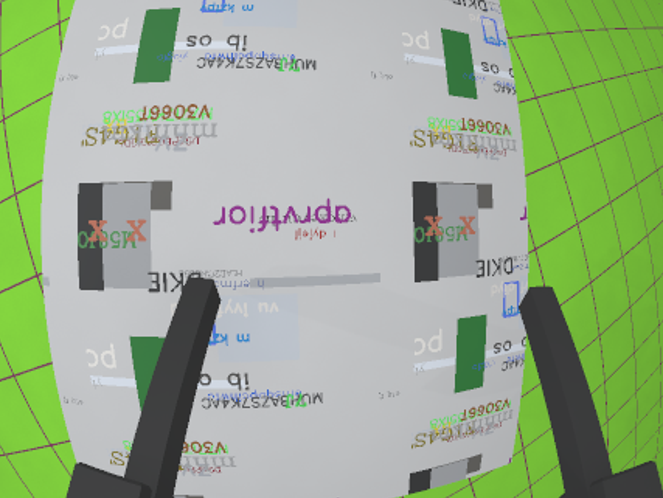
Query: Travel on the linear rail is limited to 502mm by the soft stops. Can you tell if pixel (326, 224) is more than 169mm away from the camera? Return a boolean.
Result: False
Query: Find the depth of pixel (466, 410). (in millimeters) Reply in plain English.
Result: The range from the camera to pixel (466, 410) is 155mm.
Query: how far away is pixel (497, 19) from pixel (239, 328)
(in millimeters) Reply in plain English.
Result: From pixel (239, 328) to pixel (497, 19) it is 190mm.
